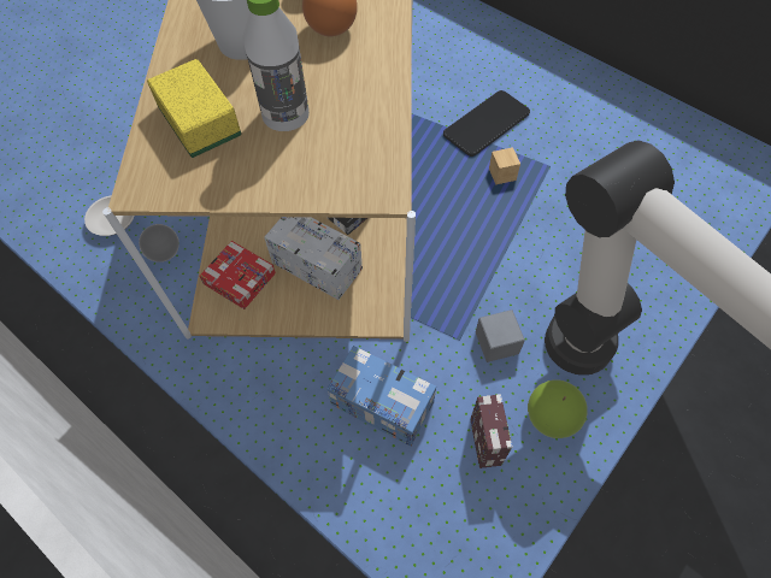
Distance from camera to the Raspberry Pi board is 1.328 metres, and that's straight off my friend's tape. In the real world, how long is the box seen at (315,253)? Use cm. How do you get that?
Depth ≈ 94.0 cm
Opposite edges: (272, 228), (356, 275)
Apparent span = √((356 − 272)² + (275 − 228)²) = 96 px
Focal length ≈ 640 px
Physical span = depth × apparent span ÷ focal length = 94.0 × 96 ÷ 640 = 14.1 cm
